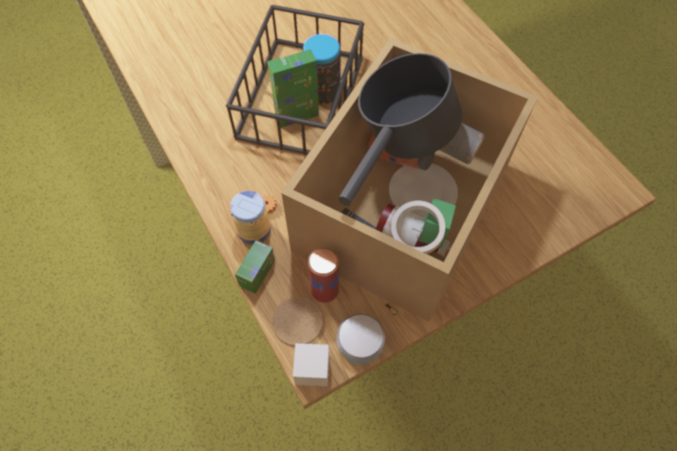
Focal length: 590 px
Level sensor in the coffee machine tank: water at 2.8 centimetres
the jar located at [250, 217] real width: 6 centimetres
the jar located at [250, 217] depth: 109 centimetres
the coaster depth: 110 centimetres
